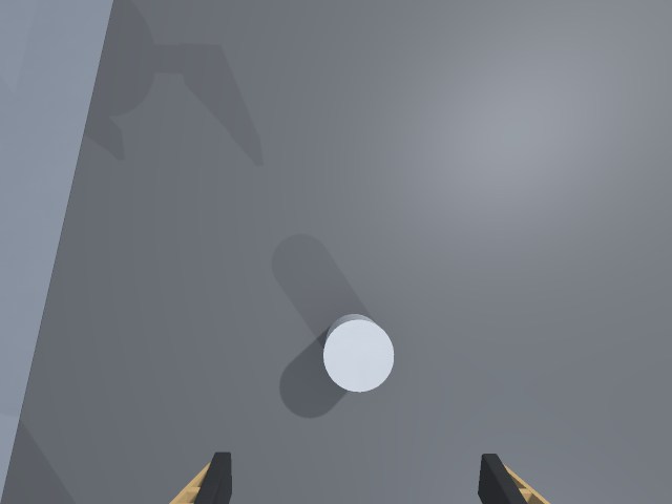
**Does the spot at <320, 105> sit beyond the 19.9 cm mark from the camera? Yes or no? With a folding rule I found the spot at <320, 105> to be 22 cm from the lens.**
Yes

